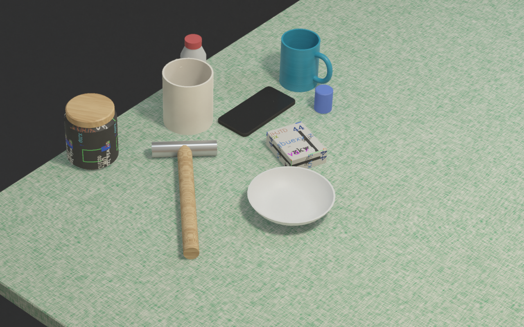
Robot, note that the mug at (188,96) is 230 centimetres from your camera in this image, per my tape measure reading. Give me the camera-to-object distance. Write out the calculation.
Depth ≈ 230.0 cm (as stated)
Answer: 230.0 cm
